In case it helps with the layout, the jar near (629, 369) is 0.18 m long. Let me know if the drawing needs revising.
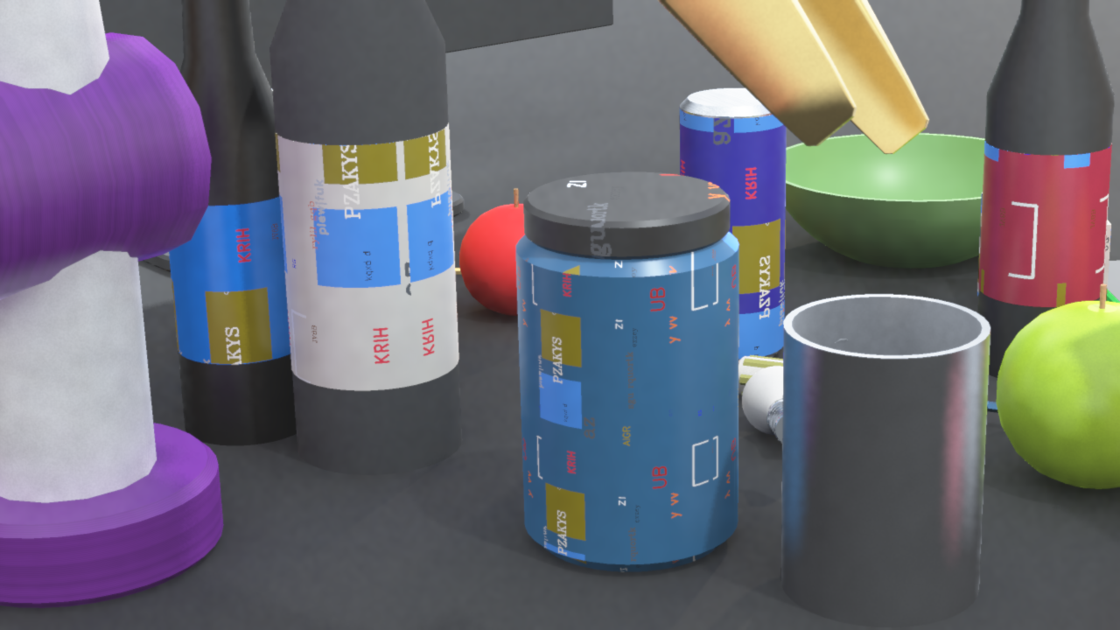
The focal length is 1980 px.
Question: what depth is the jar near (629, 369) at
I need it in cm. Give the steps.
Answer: Actual size ≈ 18.0 cm, as given
Edges: (627, 172), (627, 571)
Apparent size = 571 - 172 = 399 px
Depth = focal length · actual size / apparent size = 1980 · 18.0 / 399 = 89.3 cm
